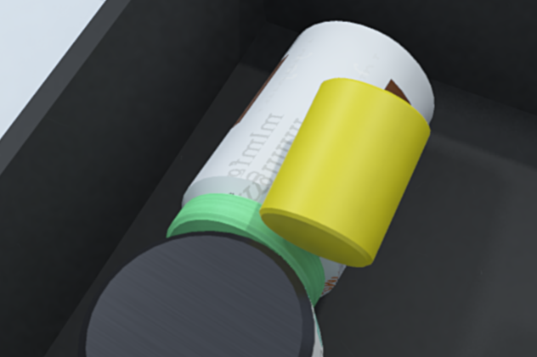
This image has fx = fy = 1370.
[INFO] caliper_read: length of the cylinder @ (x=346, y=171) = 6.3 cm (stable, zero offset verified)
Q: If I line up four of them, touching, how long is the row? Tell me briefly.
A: That would be 25.2 cm.
